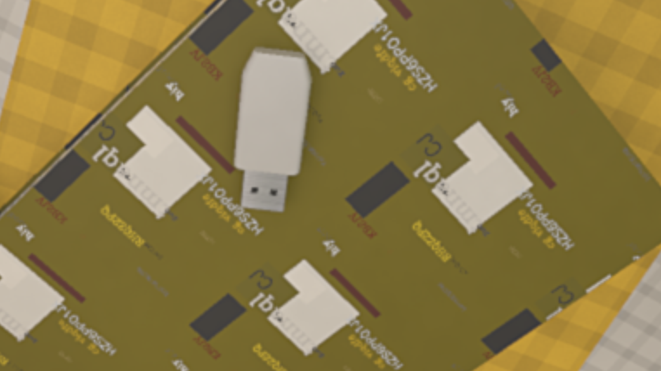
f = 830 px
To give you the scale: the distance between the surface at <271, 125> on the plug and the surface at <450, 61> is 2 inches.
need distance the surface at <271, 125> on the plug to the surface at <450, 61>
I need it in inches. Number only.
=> 2
